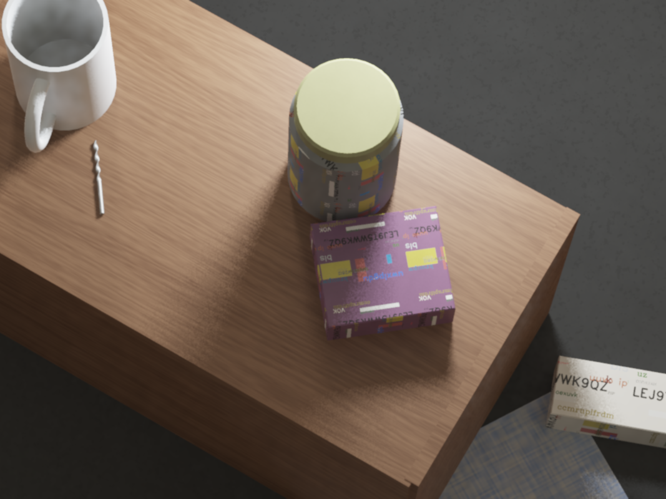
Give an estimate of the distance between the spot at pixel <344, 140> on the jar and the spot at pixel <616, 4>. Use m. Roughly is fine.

0.5 m

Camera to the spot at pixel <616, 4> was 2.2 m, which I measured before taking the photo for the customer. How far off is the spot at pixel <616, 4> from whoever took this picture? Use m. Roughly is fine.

2.2 m

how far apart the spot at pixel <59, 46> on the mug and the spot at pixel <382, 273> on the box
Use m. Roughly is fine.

0.3 m

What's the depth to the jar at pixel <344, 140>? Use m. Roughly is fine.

1.8 m

